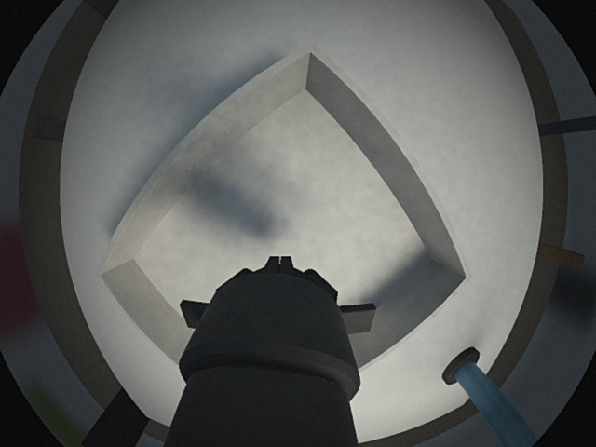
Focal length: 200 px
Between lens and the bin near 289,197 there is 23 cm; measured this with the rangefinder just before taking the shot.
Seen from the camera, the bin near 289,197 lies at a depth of 23 cm.
